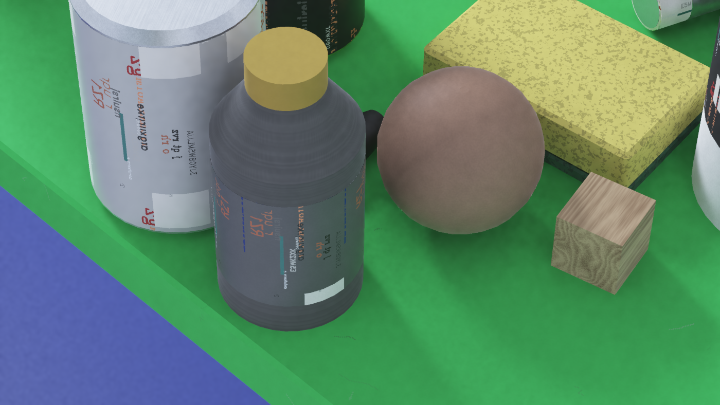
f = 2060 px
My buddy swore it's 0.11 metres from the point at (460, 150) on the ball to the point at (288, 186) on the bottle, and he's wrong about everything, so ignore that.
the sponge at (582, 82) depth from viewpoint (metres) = 0.85
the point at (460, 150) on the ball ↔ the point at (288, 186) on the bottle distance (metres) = 0.08
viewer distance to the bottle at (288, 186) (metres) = 0.74
